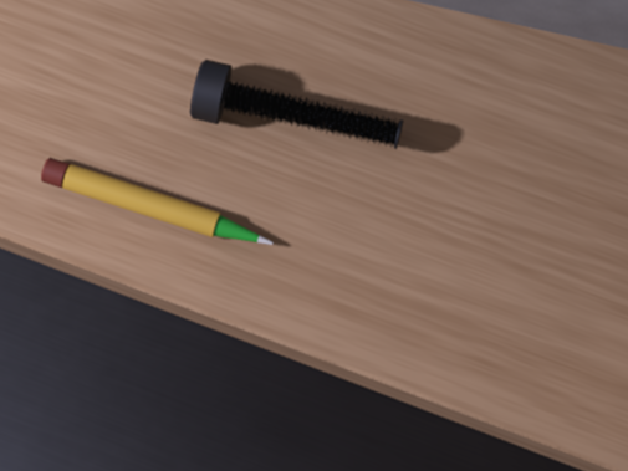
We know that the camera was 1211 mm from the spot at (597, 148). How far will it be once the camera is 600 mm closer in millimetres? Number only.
611
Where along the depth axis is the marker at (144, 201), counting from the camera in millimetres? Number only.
1189
